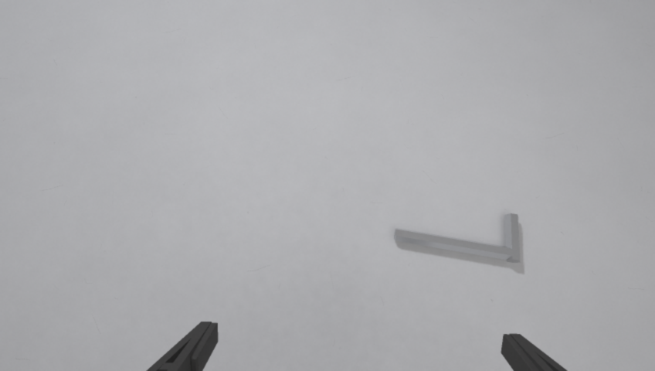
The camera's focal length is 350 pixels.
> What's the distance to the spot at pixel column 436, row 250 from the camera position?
24.4 centimeters.
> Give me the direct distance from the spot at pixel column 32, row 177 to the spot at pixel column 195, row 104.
13.9 centimeters.
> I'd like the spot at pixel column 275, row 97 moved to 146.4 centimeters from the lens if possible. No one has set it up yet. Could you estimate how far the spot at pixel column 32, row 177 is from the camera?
27.6 centimeters.
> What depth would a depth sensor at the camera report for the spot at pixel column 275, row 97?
30.3 centimeters.
